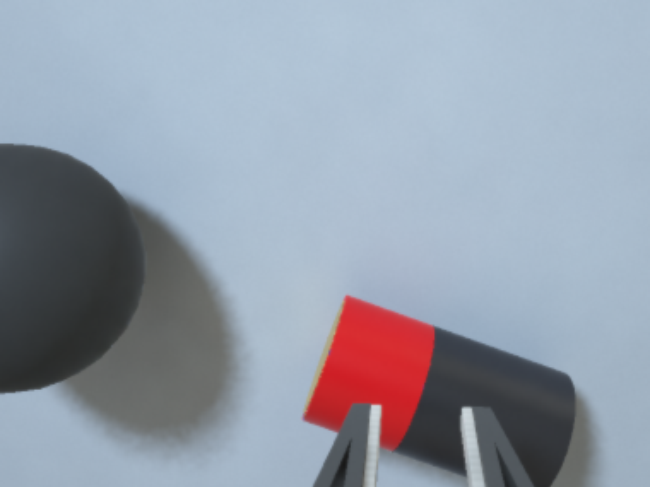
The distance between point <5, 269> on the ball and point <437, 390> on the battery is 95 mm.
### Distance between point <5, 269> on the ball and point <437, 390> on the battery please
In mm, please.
It comes to 95 mm.

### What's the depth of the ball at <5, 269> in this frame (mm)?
The camera is 144 mm from the ball at <5, 269>.

